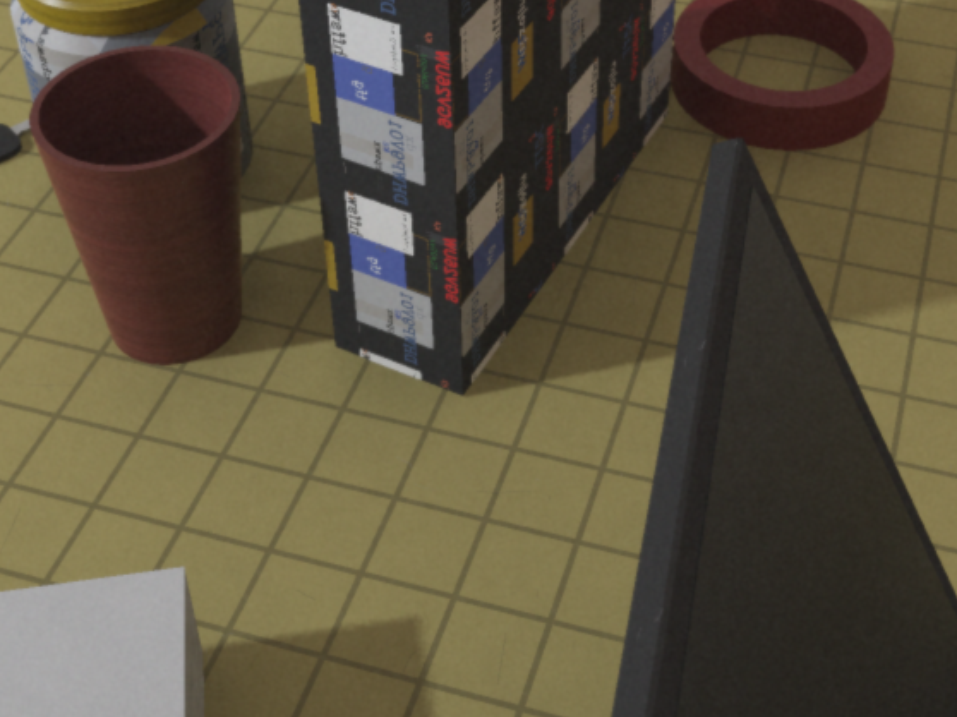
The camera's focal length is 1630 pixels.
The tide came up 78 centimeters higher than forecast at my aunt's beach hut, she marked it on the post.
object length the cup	12 centimeters
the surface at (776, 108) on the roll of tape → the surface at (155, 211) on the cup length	28 centimeters
